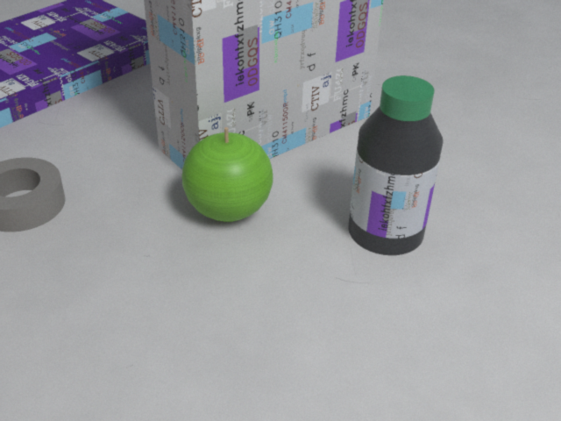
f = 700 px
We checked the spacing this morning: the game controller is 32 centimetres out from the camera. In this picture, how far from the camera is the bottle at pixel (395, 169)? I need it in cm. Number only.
41.1
